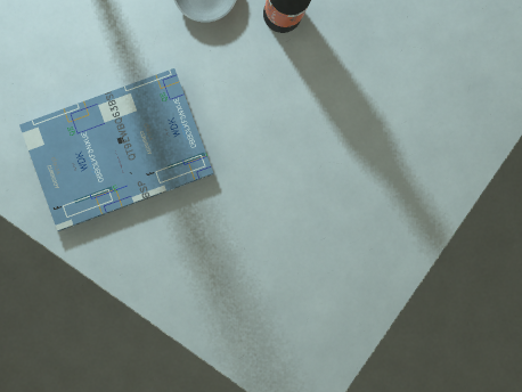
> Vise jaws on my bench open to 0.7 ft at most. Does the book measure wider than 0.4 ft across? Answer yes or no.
yes
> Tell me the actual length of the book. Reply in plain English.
Along its longest axis, the book measures 0.8 ft.
